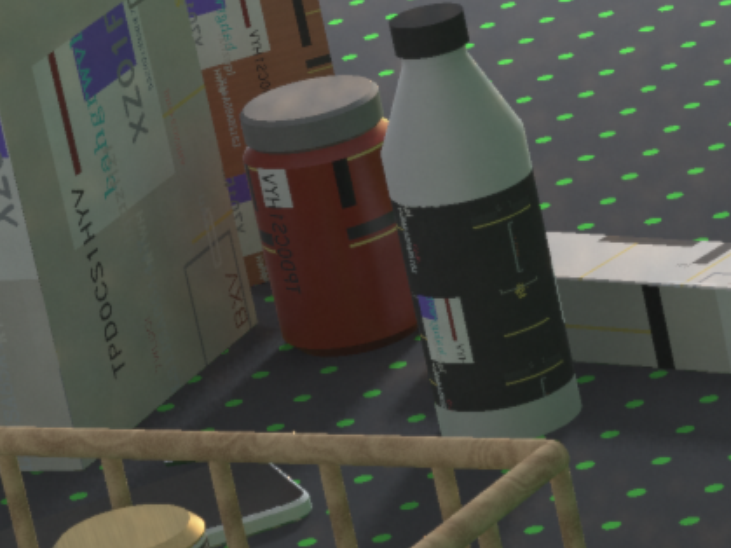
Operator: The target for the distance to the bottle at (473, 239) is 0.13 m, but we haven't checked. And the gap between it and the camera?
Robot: 2.28 m.
